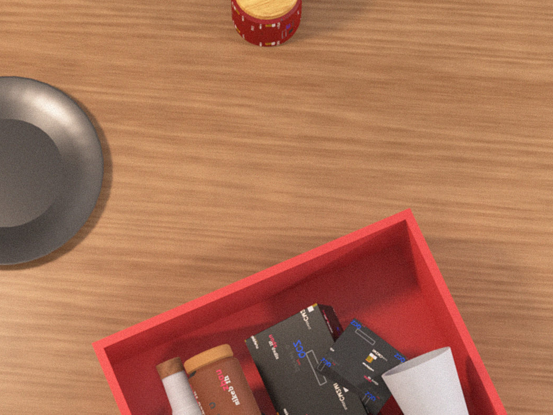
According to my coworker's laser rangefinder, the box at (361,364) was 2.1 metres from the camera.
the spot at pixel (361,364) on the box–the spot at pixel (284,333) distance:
0.1 metres
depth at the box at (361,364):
2.1 metres
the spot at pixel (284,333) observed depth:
2.13 metres
